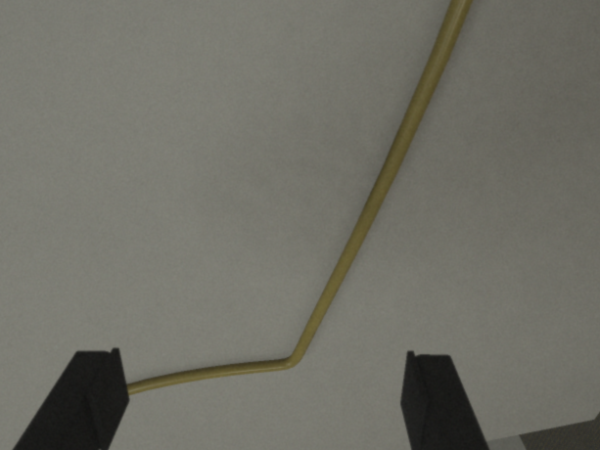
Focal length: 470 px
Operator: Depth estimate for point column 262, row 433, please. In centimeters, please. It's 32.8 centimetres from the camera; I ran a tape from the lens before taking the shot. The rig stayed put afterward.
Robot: The answer is 32.8 centimetres.
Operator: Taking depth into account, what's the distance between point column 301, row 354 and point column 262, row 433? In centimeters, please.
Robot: It comes to 10.9 centimetres.
